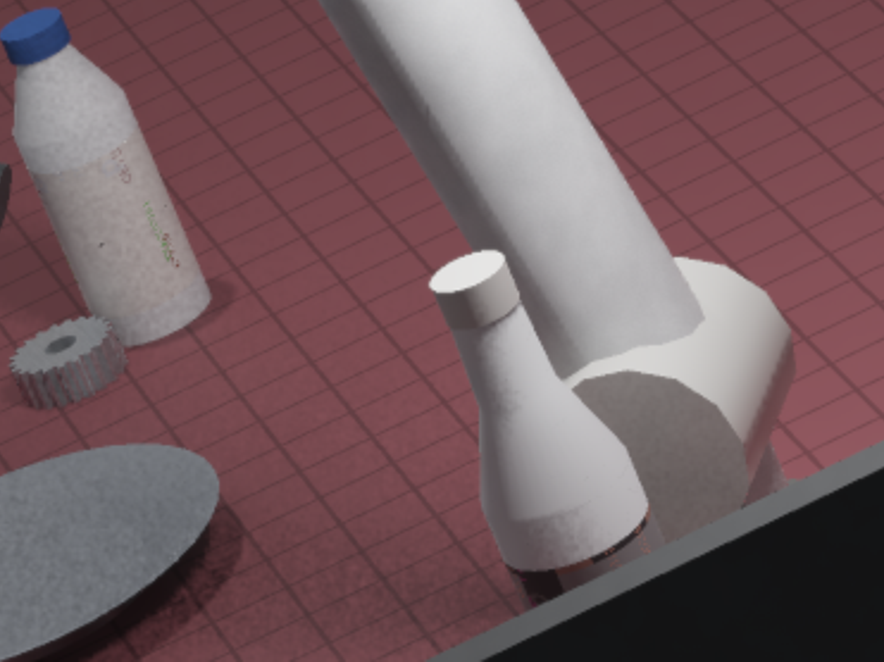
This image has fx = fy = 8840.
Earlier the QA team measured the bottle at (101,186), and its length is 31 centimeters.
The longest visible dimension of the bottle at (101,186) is 31 centimeters.
